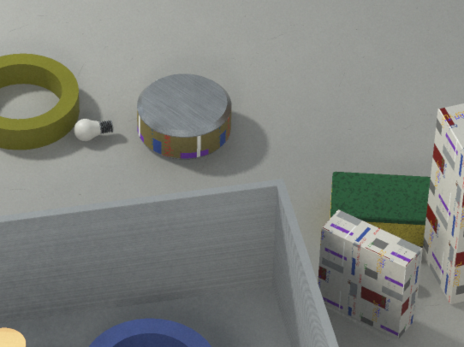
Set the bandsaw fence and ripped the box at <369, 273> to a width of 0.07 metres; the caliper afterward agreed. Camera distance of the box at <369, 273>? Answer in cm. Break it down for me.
Physical size ≈ 7.0 cm (as stated)
Endpoints: (320, 252), (417, 296)
Size in the image = sqrt((417 - 320)^2 + (296 - 252)^2) = 107 px
Focal length ≈ 2430 px
Distance = focal length * physical size / size in the image = 2430 * 7.0 / 107 = 159.0 cm
